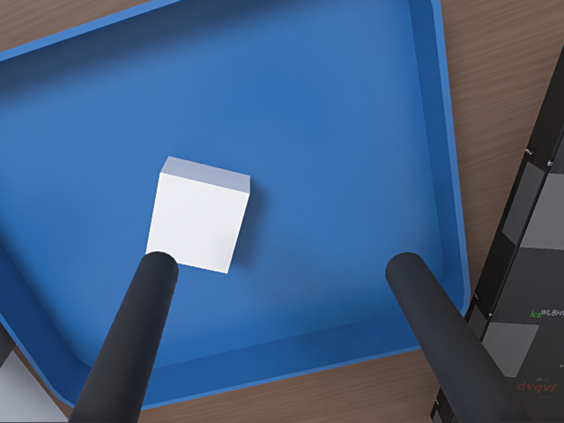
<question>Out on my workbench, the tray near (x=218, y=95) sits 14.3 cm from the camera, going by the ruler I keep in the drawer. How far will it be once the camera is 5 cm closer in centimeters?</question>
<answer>9.3</answer>
